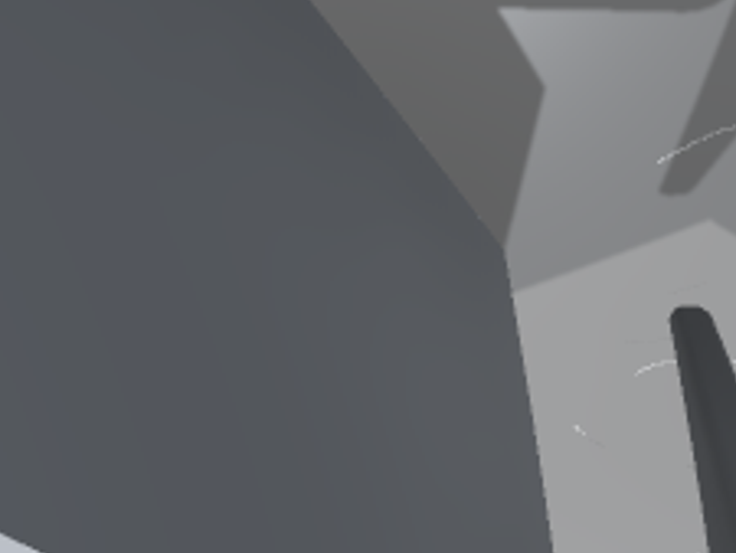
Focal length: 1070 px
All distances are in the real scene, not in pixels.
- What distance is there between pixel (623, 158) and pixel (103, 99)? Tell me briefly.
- Estimated: 0.081 metres.
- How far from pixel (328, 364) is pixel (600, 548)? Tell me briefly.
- approx 0.179 metres
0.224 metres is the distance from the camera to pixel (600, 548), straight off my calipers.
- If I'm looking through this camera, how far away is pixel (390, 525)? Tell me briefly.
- It's 0.076 metres away.
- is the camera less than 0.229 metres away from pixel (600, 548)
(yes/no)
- yes
